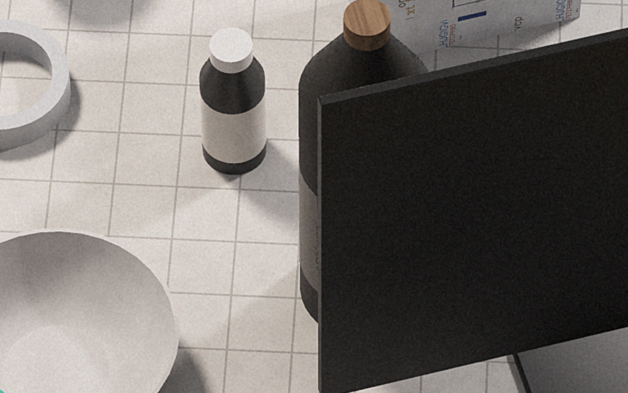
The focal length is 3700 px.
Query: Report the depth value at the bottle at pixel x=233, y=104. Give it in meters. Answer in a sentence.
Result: I'd say 2.58 m.
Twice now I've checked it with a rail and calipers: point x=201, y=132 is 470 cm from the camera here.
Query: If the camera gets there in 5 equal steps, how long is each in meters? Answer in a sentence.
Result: It works out to 0.94 m.
